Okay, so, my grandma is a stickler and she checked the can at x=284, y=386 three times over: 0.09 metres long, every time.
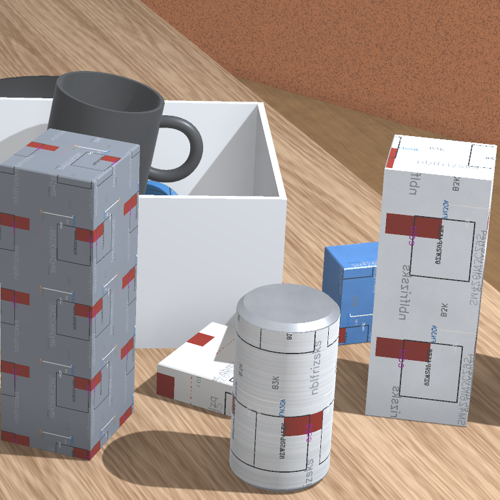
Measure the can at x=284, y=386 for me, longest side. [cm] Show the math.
Physical size ≈ 9.0 cm, as given
There's nothing to calculate: the length is 9.0 cm.
